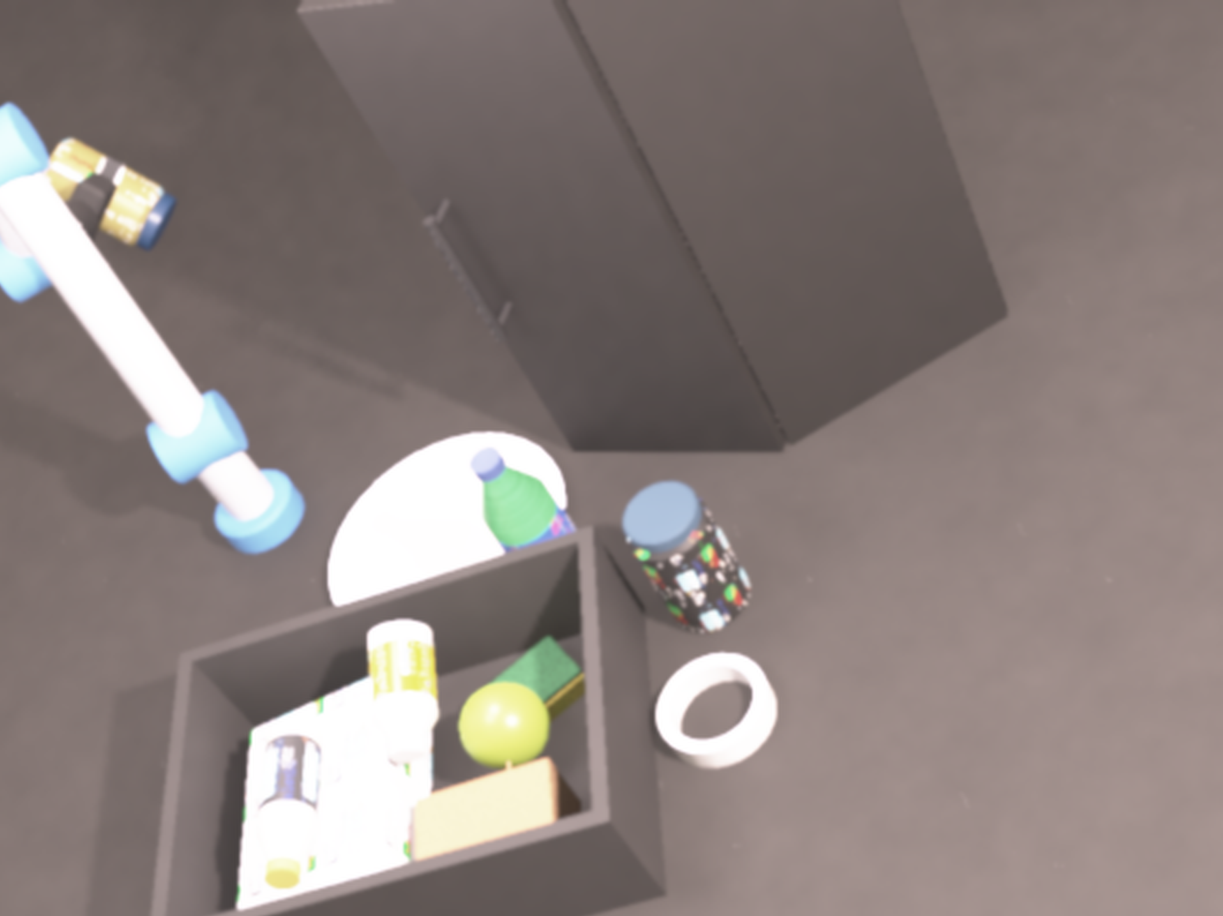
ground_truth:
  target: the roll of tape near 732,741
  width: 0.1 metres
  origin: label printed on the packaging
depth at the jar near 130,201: 2.2 metres
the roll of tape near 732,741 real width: 0.1 metres
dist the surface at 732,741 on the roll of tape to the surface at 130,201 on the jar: 0.9 metres
